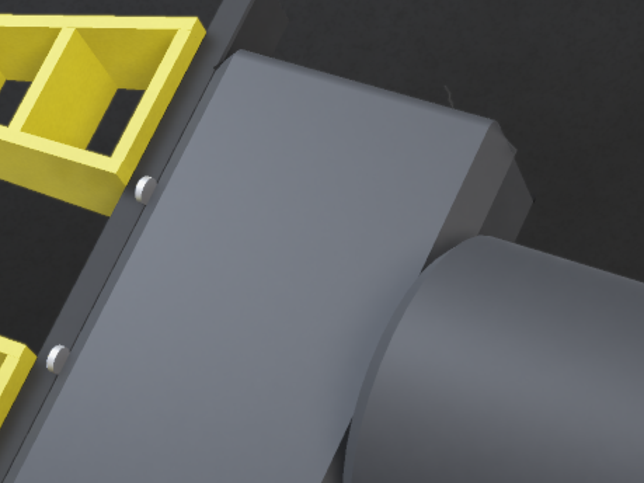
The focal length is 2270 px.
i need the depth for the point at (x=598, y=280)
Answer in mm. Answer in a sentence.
The z-distance from the camera to the point at (x=598, y=280) is 356 millimetres.
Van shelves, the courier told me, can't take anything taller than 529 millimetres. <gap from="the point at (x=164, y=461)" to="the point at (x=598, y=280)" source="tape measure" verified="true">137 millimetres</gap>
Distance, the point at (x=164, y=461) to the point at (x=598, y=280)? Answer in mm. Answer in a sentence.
The straight-line distance between the point at (x=164, y=461) and the point at (x=598, y=280) is 137 millimetres.
